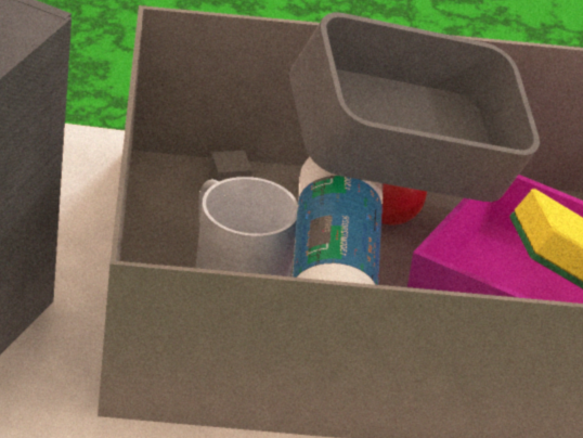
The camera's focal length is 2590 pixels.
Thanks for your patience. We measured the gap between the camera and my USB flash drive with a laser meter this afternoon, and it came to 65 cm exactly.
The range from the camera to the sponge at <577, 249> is 224 cm.
